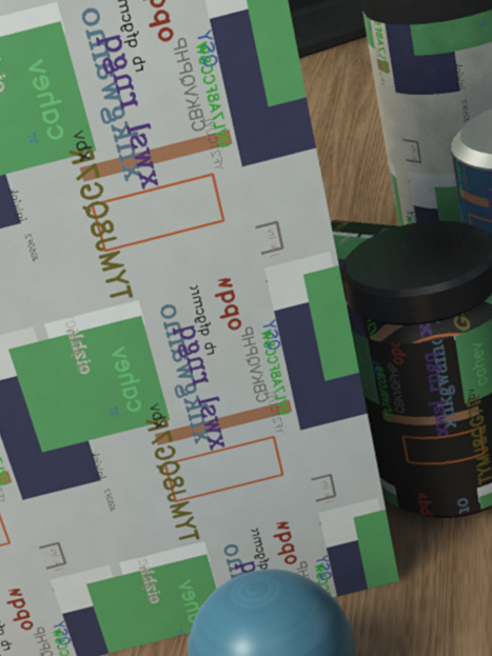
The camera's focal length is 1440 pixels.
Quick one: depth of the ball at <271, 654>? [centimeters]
about 45.3 centimeters

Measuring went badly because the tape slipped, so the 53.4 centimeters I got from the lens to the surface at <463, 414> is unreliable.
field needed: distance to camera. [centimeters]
about 54.2 centimeters

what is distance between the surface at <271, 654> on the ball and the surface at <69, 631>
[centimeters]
about 10.9 centimeters

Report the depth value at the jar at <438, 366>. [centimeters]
about 53.2 centimeters

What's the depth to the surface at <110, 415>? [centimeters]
about 49.4 centimeters

